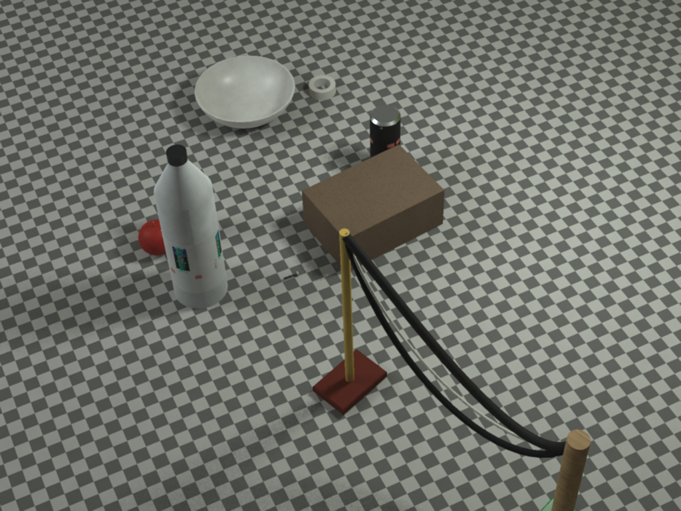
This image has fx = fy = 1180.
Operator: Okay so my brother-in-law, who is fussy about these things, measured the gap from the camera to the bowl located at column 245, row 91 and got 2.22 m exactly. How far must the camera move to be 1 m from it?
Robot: 1.22 m.
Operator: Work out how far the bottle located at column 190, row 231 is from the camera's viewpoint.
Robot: About 1.75 m.
